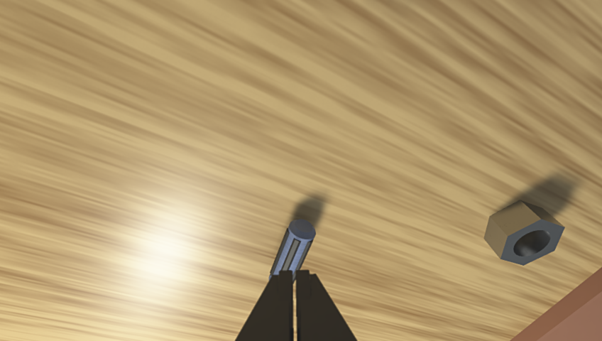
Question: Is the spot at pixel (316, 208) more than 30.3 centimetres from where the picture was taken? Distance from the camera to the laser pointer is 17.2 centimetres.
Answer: No.

